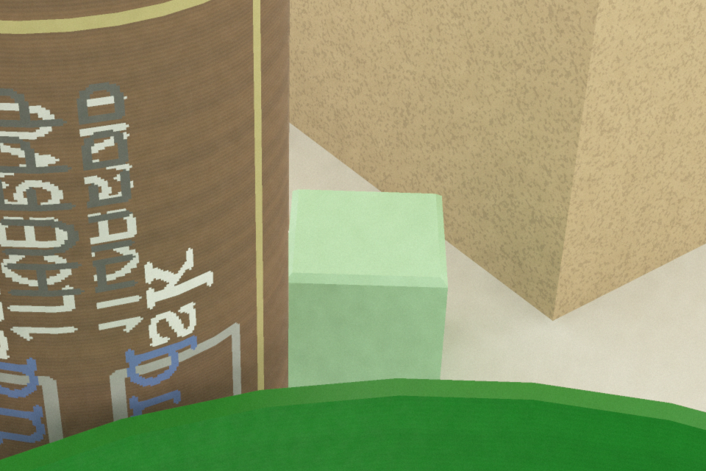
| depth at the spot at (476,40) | 10.4 inches |
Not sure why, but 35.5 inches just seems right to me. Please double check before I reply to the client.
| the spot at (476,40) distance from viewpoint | 10.4 inches |
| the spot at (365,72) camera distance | 11.7 inches |
